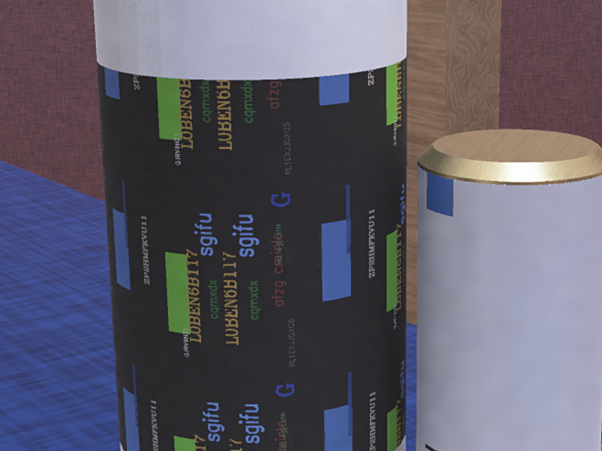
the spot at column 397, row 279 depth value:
417 mm
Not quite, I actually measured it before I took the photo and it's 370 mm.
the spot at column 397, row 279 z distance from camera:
370 mm
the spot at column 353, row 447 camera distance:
365 mm
